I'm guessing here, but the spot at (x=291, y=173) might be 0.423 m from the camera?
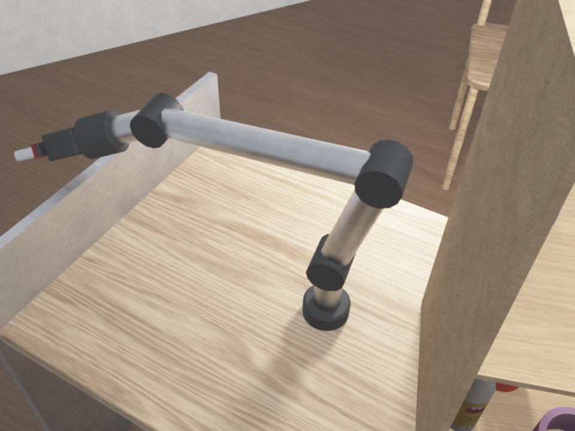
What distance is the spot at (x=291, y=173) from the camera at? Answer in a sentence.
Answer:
The range from the camera to the spot at (x=291, y=173) is 1.199 m.
